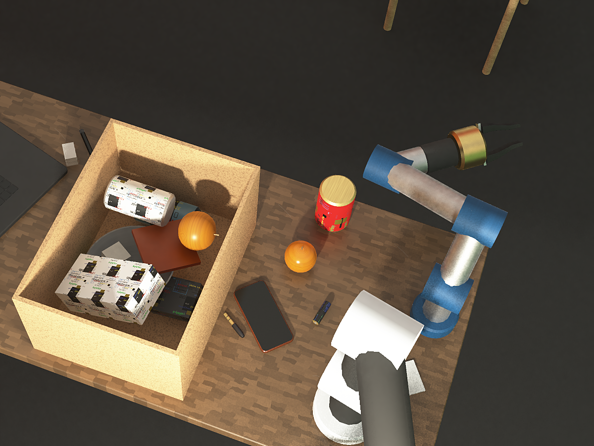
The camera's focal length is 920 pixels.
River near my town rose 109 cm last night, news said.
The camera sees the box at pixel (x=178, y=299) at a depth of 175 cm.
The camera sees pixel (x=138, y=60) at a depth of 309 cm.
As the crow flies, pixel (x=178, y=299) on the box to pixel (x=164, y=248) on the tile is 10 cm.
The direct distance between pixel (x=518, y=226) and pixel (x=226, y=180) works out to 139 cm.
